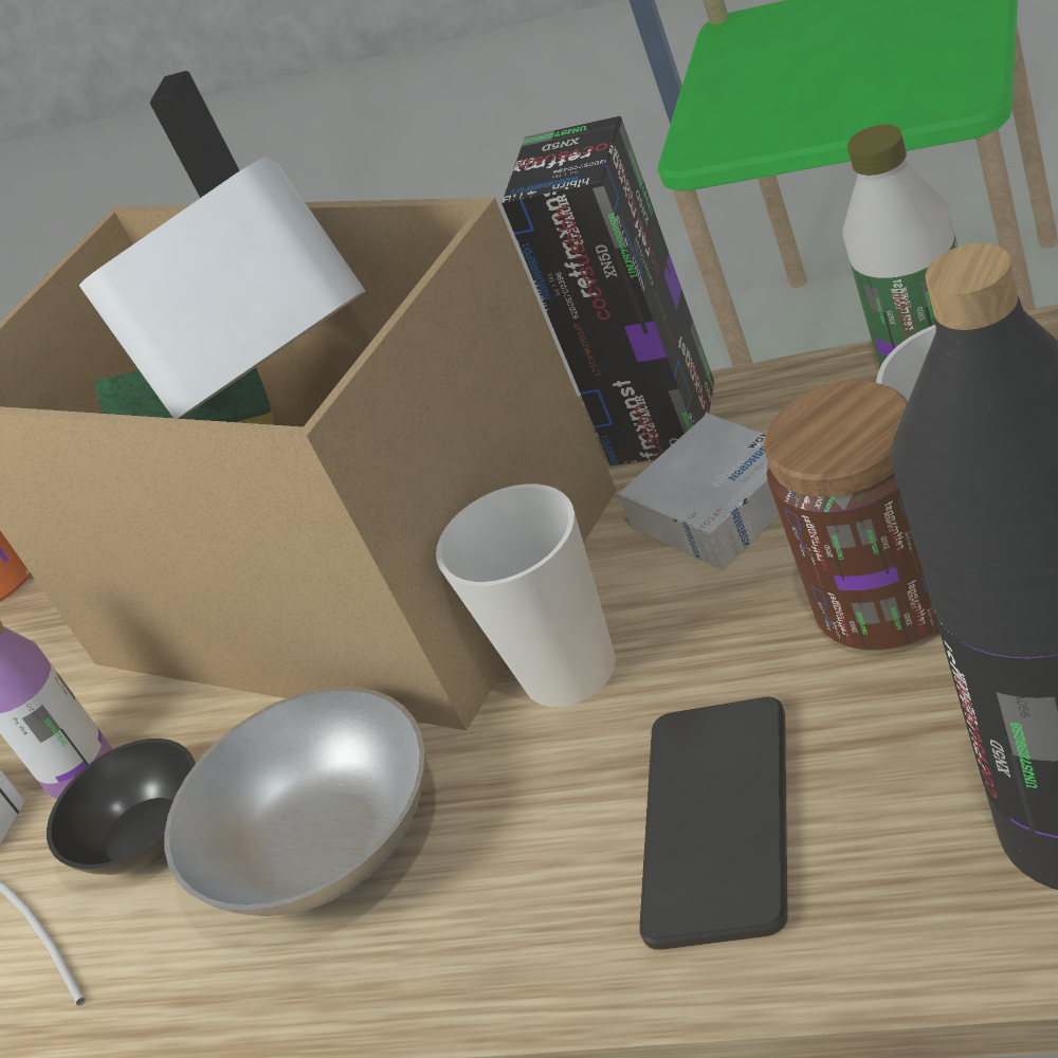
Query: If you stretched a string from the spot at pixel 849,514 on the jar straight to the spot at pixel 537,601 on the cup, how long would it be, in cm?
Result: 16.9 centimetres
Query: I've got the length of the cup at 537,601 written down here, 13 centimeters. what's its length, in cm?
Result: 13 centimetres
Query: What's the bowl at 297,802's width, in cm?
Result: 15.7 centimetres
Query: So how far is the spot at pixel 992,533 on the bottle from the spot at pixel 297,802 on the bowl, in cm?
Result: 50.9 centimetres
